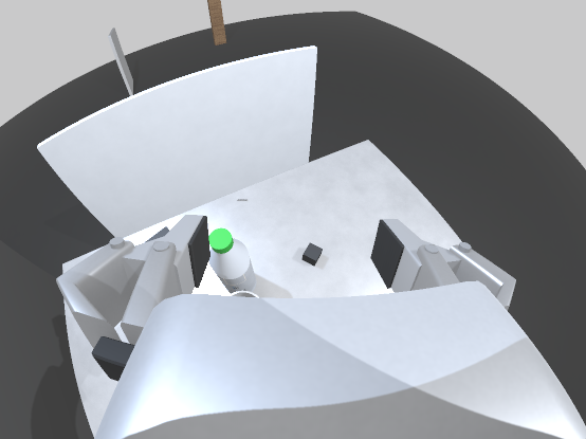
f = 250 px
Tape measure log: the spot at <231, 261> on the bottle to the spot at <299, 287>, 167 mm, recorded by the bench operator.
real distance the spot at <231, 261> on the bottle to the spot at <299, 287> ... 167 mm.
